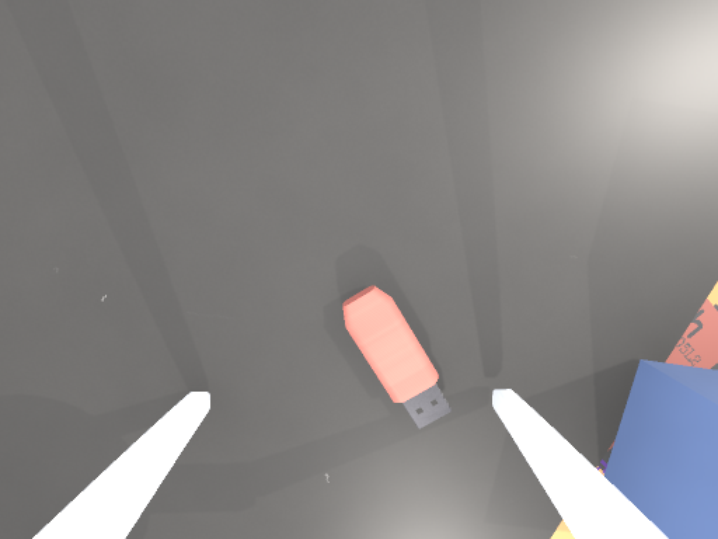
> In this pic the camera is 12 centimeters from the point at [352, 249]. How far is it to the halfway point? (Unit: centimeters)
It works out to 6 centimeters.
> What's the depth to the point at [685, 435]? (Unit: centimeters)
The camera is 11 centimeters from the point at [685, 435].
